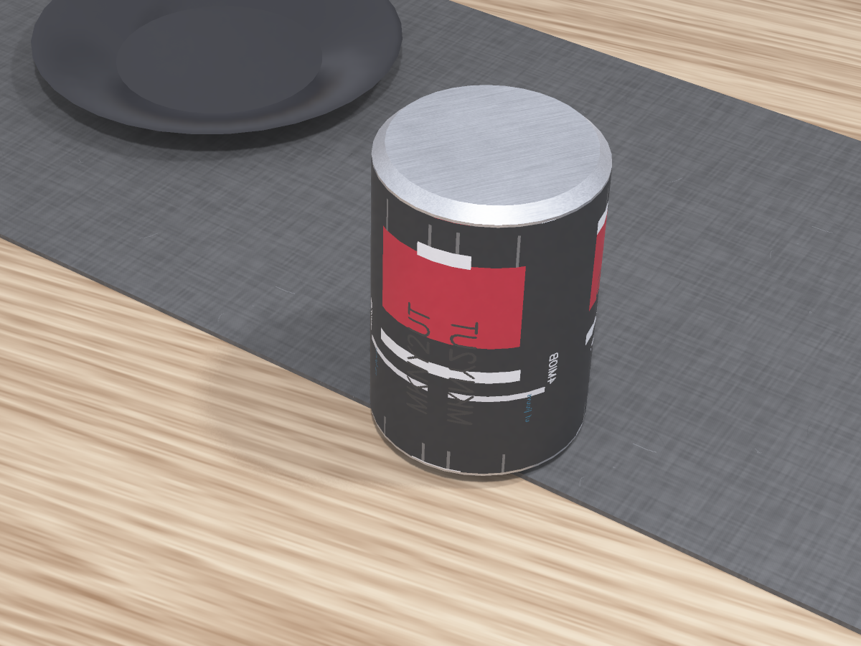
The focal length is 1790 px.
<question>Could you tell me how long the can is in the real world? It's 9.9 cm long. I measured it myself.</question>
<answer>9.9 cm end to end.</answer>
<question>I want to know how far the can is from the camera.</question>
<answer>The depth is 41.9 cm.</answer>
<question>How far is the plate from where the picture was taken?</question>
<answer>61.4 cm.</answer>
